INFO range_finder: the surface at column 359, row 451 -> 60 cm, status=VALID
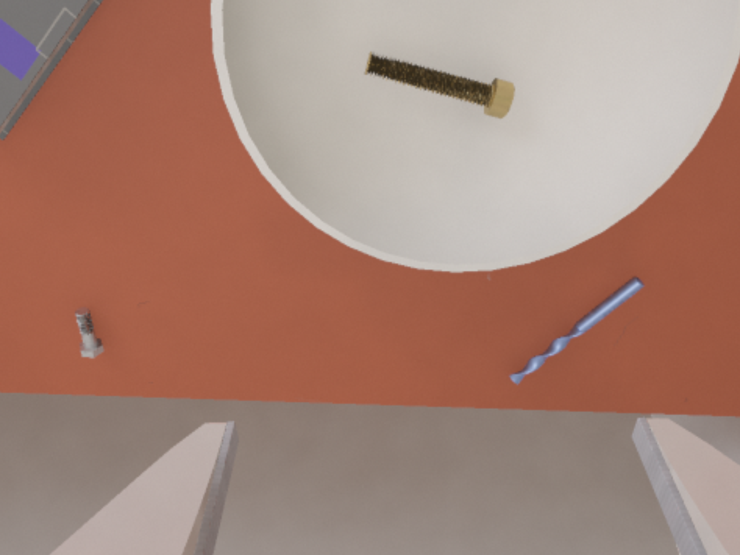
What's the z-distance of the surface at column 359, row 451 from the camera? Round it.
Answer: 60 cm
